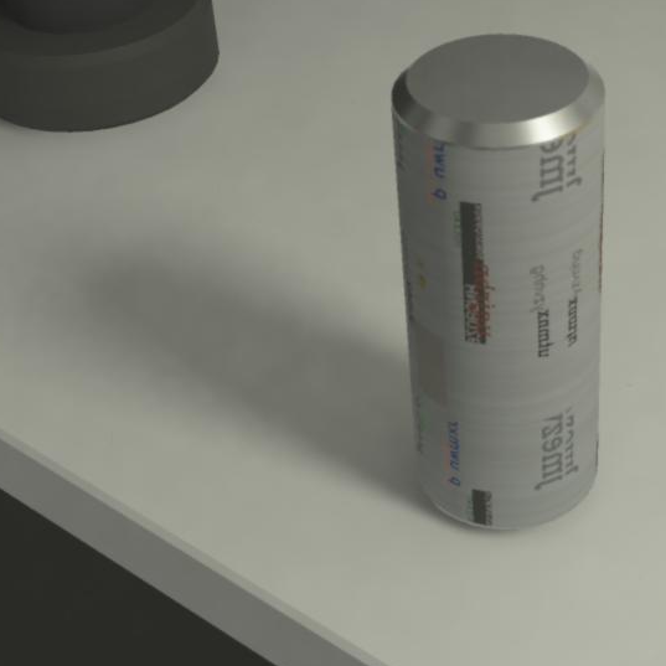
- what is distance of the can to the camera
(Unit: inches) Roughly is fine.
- approx. 15 inches
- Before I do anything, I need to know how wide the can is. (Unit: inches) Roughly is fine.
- approx. 2 inches
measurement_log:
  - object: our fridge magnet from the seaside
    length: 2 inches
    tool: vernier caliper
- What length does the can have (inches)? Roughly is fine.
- approx. 5 inches
